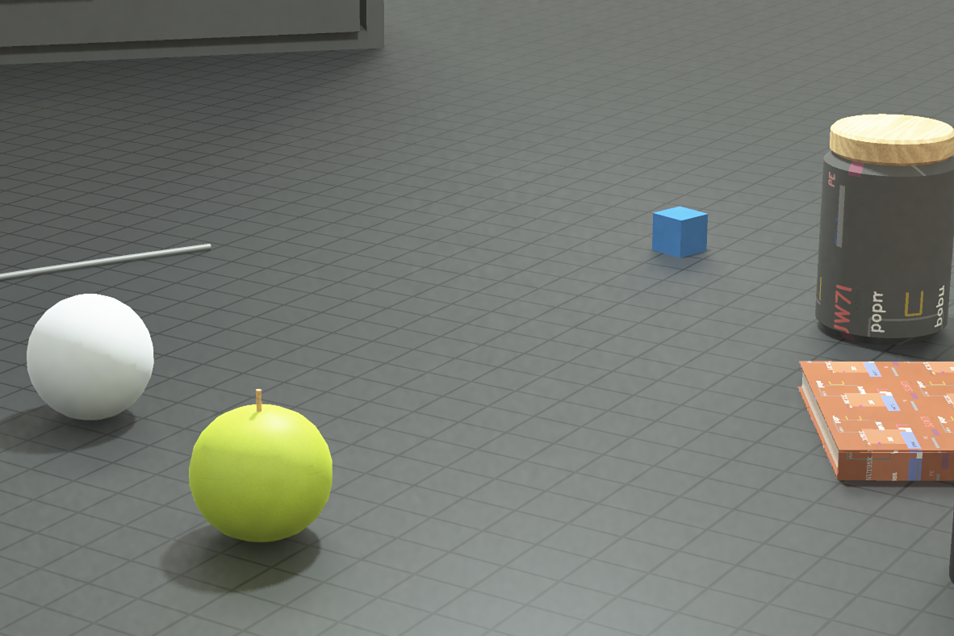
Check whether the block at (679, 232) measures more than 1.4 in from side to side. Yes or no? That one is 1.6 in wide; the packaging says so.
Yes.

